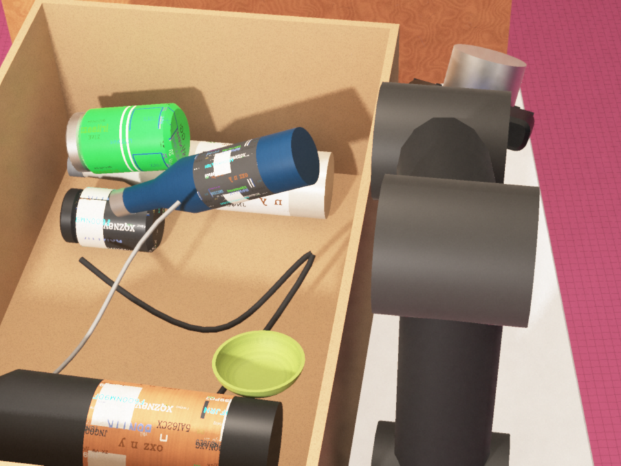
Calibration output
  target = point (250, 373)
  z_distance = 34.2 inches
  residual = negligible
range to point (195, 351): 39.9 inches.
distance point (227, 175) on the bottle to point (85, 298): 6.7 inches.
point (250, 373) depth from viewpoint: 34.2 inches.
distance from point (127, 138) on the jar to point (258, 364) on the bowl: 10.2 inches.
